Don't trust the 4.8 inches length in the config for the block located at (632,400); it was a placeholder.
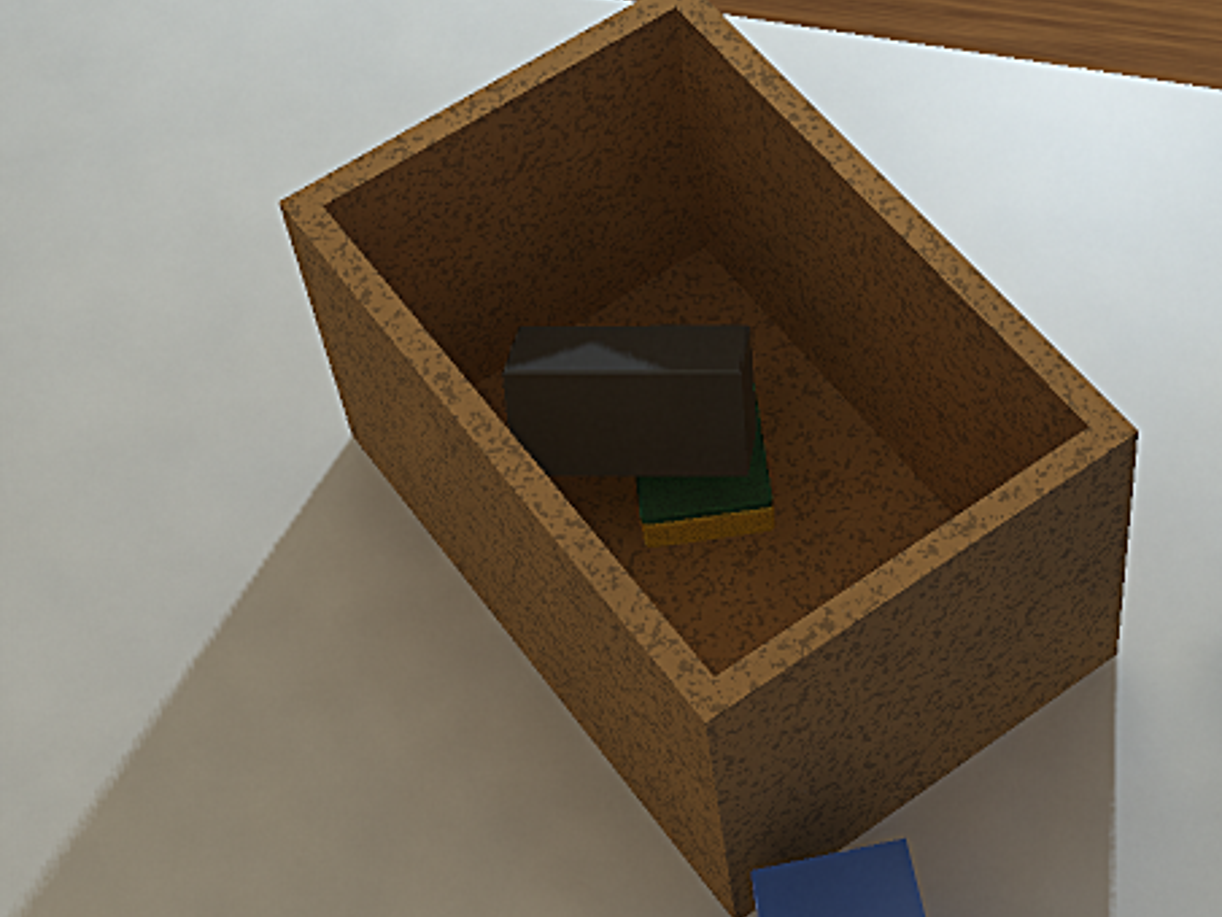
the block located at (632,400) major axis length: 4.2 inches
